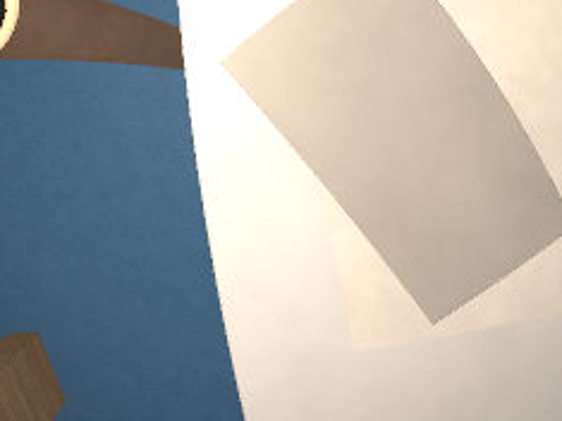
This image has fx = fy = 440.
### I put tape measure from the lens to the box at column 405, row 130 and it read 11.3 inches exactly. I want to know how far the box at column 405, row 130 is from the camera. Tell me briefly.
11.3 inches.

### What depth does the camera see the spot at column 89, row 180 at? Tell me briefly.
47.9 inches from the camera.

